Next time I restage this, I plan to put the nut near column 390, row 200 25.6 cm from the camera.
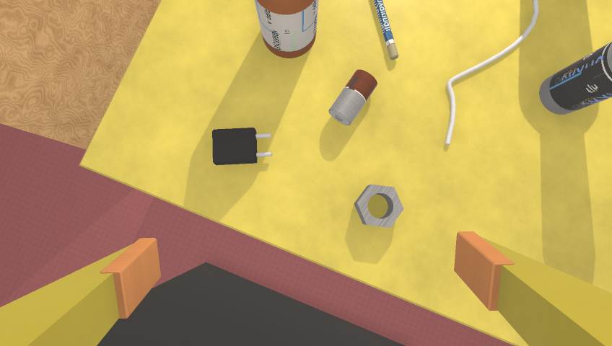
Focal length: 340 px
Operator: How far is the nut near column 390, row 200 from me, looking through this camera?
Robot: 32.4 cm
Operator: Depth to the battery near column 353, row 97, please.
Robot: 32.6 cm
